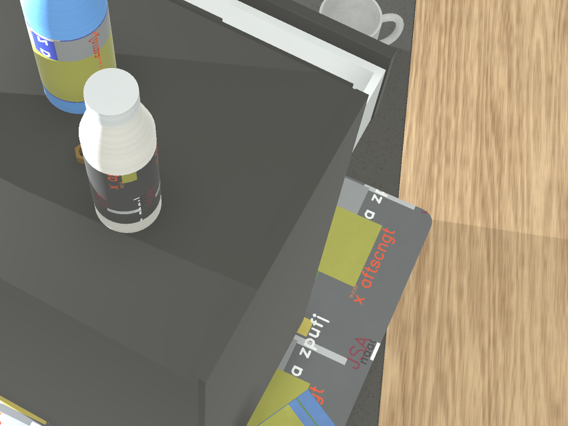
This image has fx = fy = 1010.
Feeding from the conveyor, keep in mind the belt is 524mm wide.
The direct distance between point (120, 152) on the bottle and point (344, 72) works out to 412mm.
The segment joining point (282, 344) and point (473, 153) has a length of 1069mm.
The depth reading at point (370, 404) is 1151mm.
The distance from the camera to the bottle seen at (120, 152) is 569mm.
